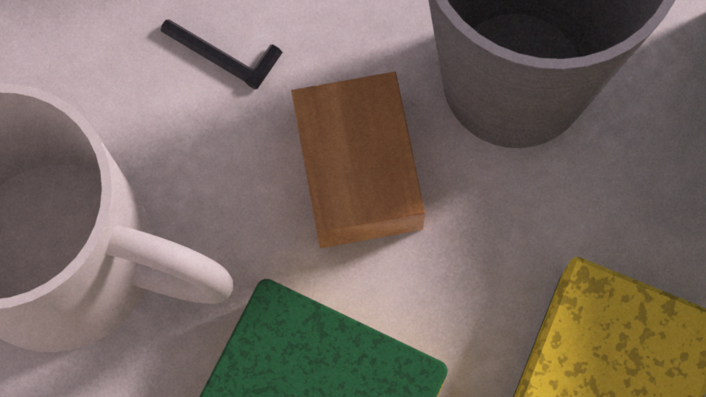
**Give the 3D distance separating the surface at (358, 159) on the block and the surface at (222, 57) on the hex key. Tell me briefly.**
Roughly 0.071 m in a straight line.

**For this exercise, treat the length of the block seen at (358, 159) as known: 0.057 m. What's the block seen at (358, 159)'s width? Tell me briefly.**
0.038 m wide.

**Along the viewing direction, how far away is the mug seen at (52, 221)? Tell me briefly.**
Depth: 0.481 m.

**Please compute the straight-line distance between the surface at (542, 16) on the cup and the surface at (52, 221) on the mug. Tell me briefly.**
Straight line: 0.195 m.

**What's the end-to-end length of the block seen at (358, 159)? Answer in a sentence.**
It's 0.057 m long.

